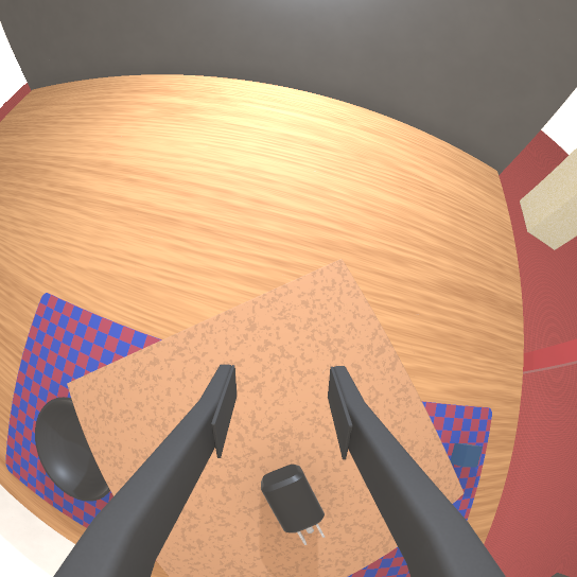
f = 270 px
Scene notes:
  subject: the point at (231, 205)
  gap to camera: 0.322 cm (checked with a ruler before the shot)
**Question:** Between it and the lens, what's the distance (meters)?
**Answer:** That 0.322 cm doesn't fit this picture. I'd estimate 0.322 m.

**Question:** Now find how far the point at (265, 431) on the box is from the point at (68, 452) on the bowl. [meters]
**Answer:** That's roughly 0.243 m.

